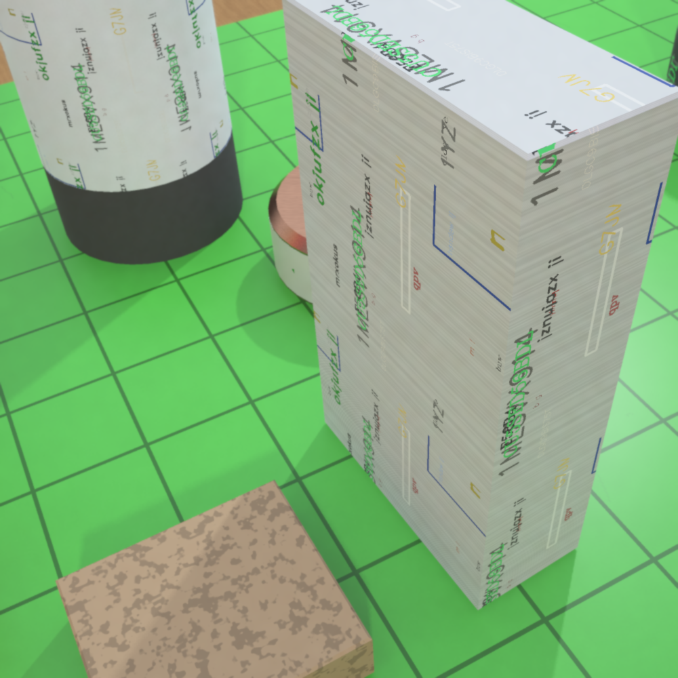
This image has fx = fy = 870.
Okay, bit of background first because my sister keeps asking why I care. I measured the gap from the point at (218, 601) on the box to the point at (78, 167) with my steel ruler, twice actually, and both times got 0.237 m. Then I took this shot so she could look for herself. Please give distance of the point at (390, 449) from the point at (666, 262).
Straight line: 0.208 m.

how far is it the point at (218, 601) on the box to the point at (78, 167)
It's 0.237 m.

